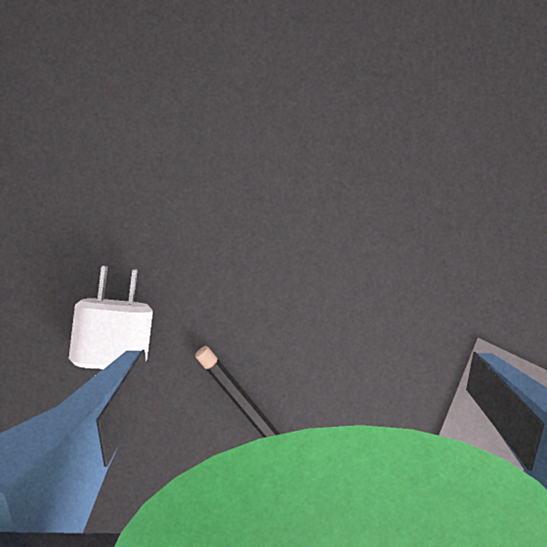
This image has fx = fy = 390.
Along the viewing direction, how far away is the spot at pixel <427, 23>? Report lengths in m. 0.214 meters
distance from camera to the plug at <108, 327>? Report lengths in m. 0.162 meters
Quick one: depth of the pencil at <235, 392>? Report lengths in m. 0.19 meters
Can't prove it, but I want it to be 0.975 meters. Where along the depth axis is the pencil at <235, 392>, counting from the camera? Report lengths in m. 0.19 meters
